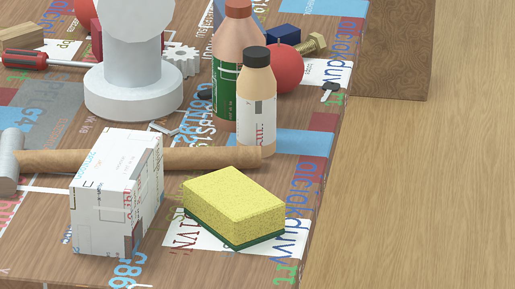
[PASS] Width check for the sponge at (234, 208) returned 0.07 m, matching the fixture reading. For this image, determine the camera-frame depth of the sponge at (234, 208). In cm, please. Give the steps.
Physical span = 7.0 cm, as given
Edge pixels: (214, 235), (253, 181)
Span in the image = √((253 - 214)² + (235 - 181)²) = 67 px
Focal length ≈ 1580 px
Distance = focal length · physical span / span in the image = 1580 · 7.0 / 67 = 165.1 cm
